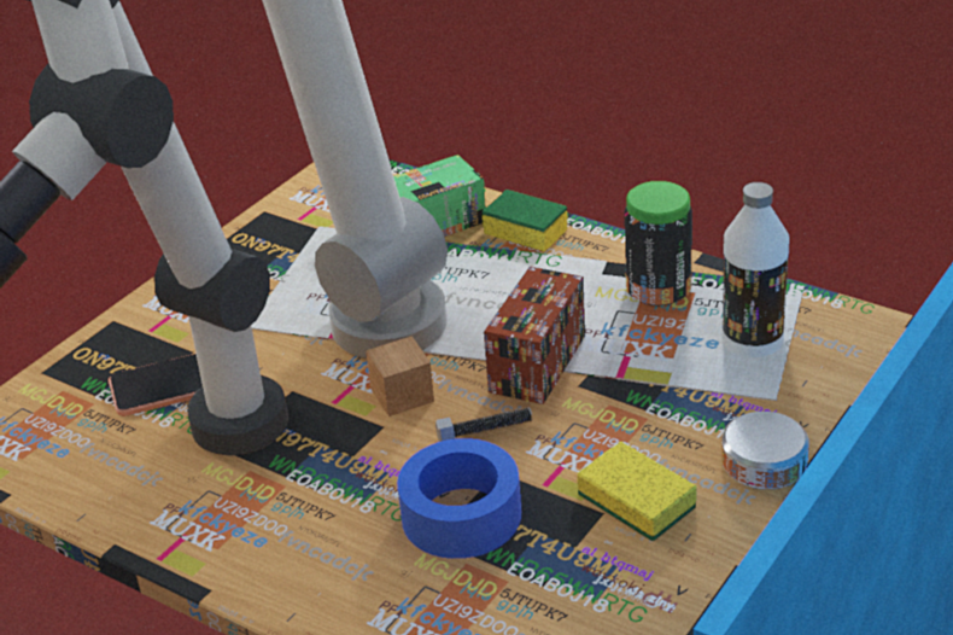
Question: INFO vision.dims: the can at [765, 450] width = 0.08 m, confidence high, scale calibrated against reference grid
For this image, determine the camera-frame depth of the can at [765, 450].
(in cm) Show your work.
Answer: Actual size ~ 8.0 cm (your figure)
Edge pixels: (721, 450), (807, 450)
Apparent size = 807 - 721 = 86 px
Focal length ~ 1590 px
Depth = focal length * actual size / apparent size = 1590 * 8.0 / 86 = 147.9 cm
